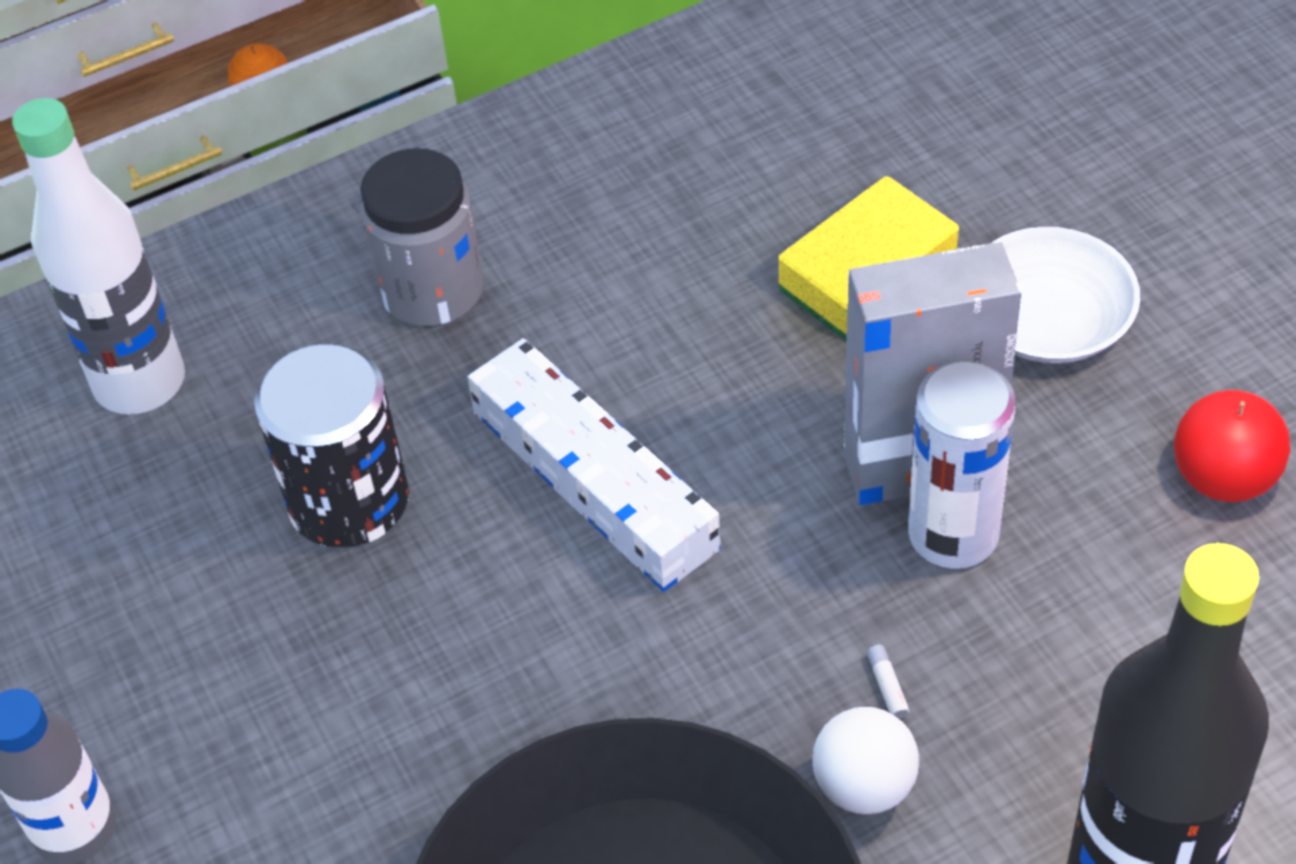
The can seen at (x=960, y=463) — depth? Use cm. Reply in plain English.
The depth is 121.2 centimeters.
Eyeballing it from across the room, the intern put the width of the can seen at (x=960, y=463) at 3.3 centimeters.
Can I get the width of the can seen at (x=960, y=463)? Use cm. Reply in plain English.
I'd put it at 5.1 centimeters.
